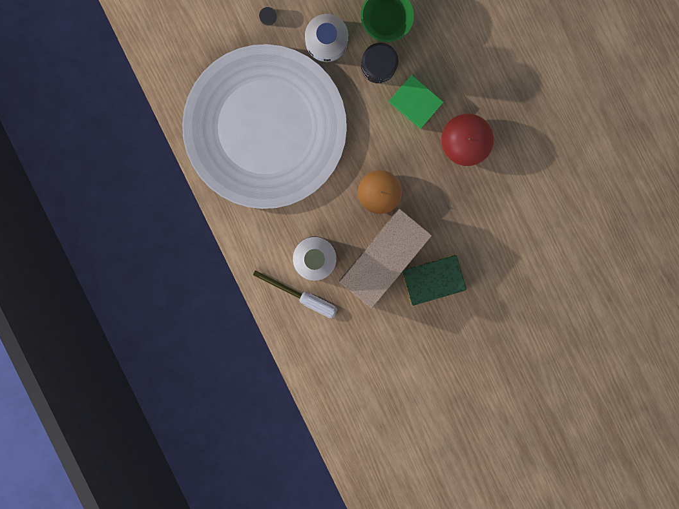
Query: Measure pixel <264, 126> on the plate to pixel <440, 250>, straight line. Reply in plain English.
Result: About 0.33m.
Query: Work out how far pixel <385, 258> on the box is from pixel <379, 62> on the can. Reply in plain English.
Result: Just about 0.29m.
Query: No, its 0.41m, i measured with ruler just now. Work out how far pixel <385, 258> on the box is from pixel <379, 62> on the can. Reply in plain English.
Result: You said it's 0.41m.
